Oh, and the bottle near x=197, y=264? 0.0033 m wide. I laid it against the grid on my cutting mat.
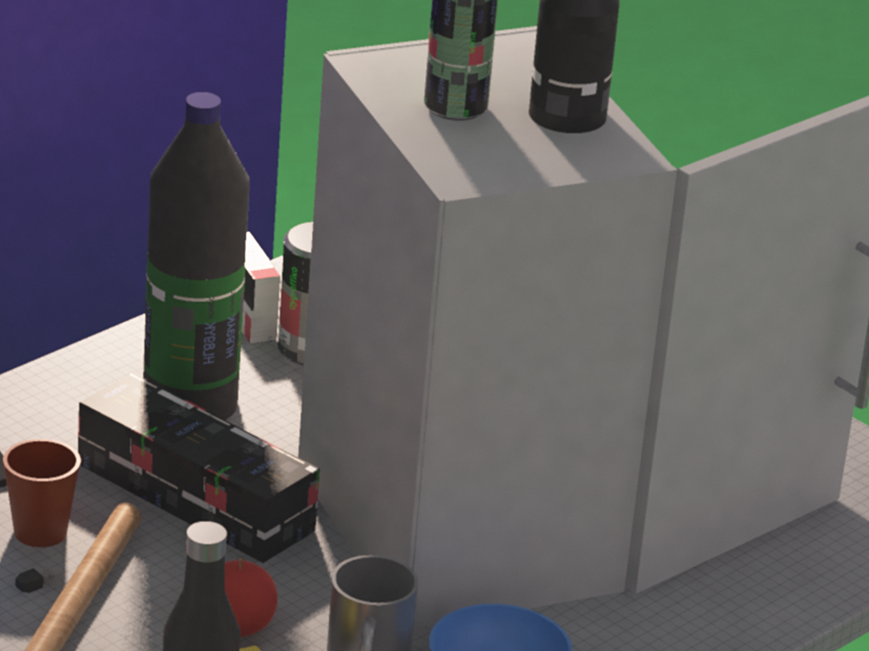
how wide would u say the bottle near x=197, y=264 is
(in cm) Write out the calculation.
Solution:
0.0033 m can't be right, so I'll go by the picture.
Distance ~ 331.4 cm
Edges: (147, 252), (245, 257)
Apparent size = sqrt((245 - 147)**2 + (257 - 252)**2) = 98 px
Focal length ~ 3730 px
Physical size = distance * apparent size / focal length = 331.4 * 98 / 3730 = 8.7 cm
